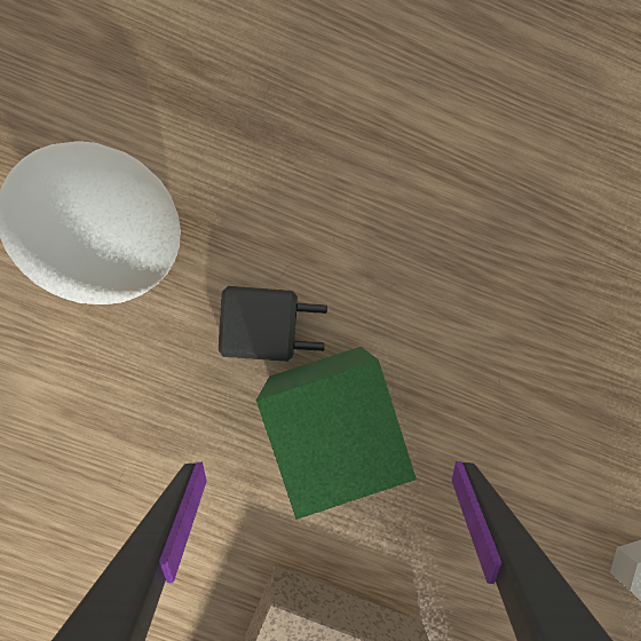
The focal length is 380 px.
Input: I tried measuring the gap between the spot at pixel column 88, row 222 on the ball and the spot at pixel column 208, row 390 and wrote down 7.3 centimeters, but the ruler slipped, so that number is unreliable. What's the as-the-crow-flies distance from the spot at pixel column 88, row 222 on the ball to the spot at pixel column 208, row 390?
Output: 10.1 centimeters
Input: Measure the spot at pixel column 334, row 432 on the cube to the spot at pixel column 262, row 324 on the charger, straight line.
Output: 6.1 centimeters
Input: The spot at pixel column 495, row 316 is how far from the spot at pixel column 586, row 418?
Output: 7.6 centimeters
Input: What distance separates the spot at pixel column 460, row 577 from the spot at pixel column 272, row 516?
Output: 10.9 centimeters
